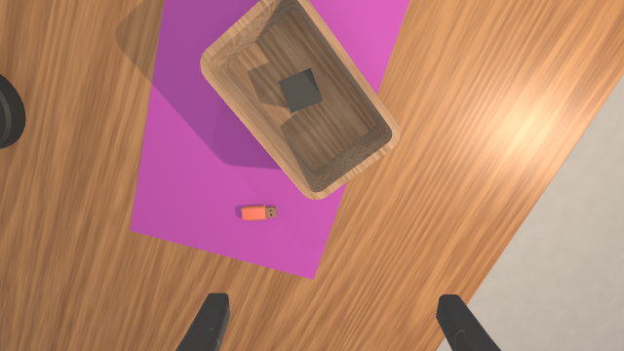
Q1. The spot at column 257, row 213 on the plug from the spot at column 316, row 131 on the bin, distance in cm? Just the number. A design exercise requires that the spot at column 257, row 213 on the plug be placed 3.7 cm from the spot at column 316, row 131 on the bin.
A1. 11.2

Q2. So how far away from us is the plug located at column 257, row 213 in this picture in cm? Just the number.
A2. 38.6

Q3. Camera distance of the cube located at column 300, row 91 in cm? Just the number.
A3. 32

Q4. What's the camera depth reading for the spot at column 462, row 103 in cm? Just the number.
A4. 35.5

